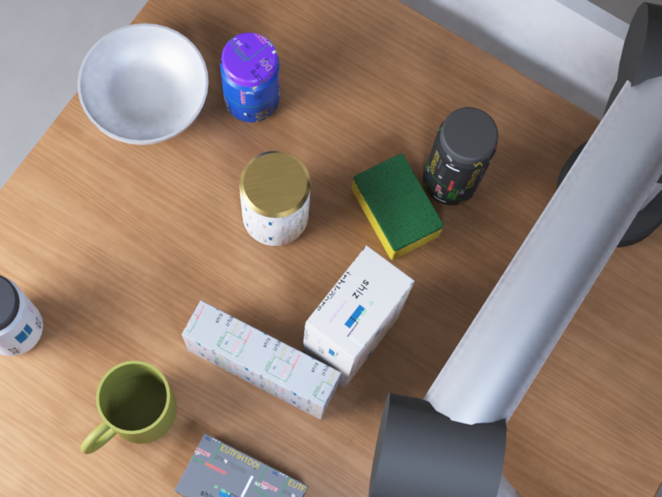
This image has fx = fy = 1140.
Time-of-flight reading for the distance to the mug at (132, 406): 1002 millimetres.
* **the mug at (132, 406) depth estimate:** 1002 millimetres
